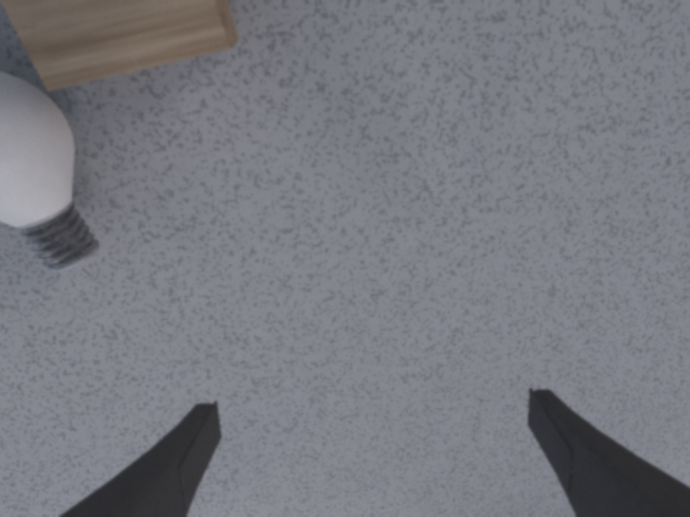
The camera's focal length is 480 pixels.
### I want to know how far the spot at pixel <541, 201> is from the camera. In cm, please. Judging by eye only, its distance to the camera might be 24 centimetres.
18.2 centimetres

